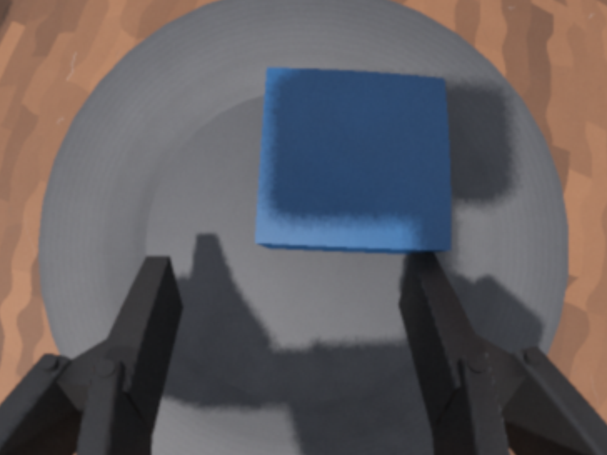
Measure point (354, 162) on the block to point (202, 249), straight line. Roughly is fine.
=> approx 7 centimeters
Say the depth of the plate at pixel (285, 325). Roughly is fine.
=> Somewhere near 14 centimeters.
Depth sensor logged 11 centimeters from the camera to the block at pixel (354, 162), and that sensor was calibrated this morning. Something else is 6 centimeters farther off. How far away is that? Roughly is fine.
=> That comes to 17 centimeters.
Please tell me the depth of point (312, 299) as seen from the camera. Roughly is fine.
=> That's 14 centimeters.
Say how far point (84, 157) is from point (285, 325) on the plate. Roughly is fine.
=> I get 10 centimeters.
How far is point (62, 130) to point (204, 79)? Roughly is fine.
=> Straight line: 7 centimeters.
